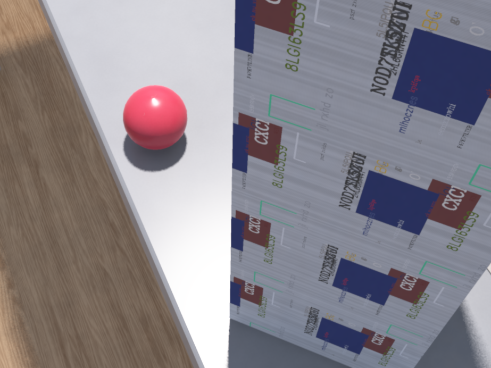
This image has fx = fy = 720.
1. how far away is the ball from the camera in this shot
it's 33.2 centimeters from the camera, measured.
33.2 centimeters
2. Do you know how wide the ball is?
3 centimeters
